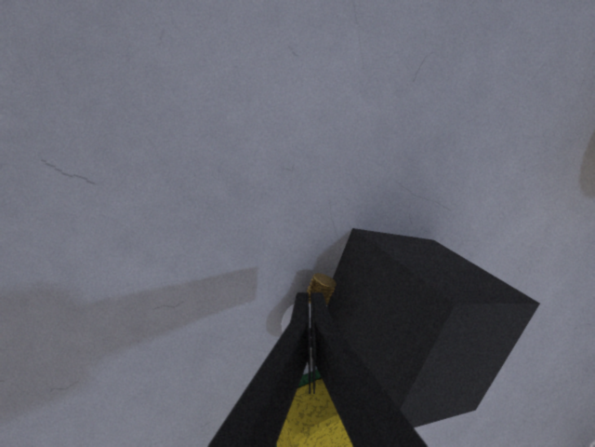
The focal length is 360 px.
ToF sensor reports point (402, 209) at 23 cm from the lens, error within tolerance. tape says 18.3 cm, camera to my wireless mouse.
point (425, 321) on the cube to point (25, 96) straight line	18 cm
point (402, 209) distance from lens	23 cm
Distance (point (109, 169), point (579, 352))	66.2 cm
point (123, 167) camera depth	14.5 cm
